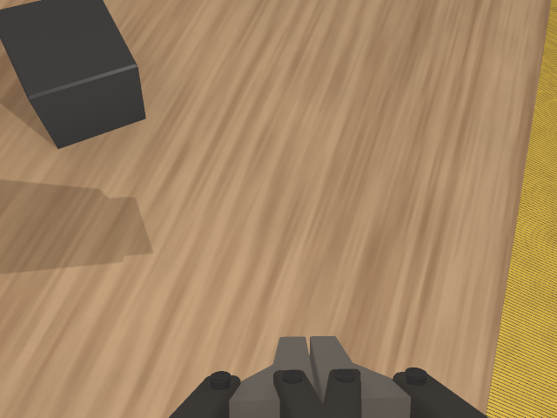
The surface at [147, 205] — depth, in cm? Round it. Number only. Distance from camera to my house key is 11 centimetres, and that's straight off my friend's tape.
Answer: 21
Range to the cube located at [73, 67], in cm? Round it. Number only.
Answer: 18
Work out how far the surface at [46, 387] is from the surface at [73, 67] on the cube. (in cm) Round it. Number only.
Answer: 14
